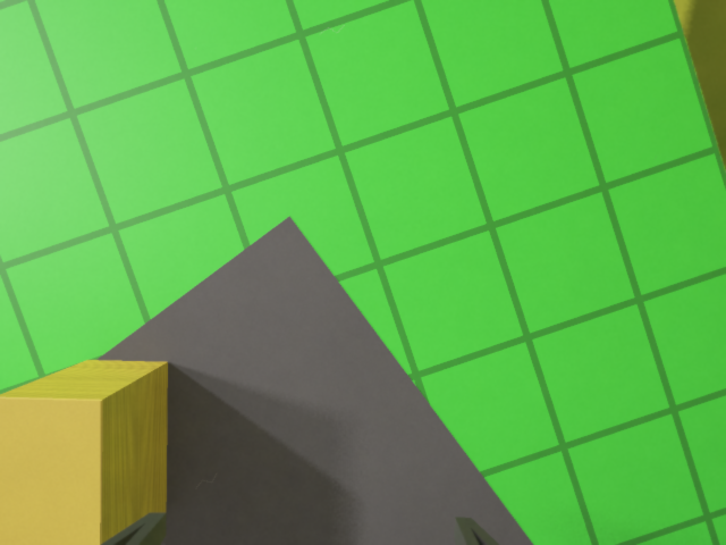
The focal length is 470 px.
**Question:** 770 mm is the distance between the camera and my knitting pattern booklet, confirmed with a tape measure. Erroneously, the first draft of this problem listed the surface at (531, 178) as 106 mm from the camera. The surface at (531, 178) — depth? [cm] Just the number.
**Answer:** 18.8

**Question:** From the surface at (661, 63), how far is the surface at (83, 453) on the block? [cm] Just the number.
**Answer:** 24.8

